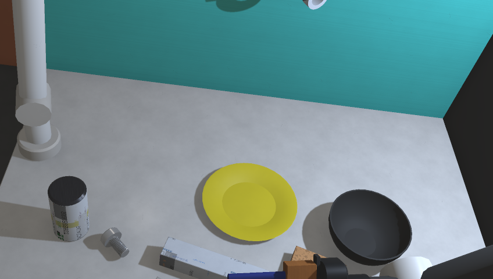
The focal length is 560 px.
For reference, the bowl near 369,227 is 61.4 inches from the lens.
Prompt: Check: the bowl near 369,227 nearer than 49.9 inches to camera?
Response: nope

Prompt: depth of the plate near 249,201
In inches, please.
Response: 61.3 inches

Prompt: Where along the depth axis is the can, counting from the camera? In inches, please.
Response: 50.6 inches

